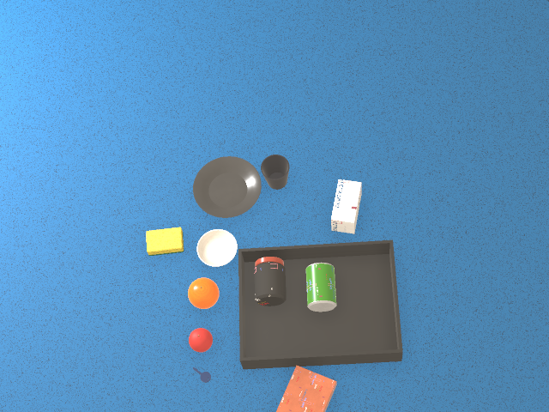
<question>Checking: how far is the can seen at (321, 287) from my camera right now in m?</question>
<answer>roughly 2.52m</answer>
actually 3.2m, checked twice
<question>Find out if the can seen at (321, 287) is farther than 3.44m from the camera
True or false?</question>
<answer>false</answer>
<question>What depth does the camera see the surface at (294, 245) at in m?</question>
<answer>roughly 3.38m</answer>
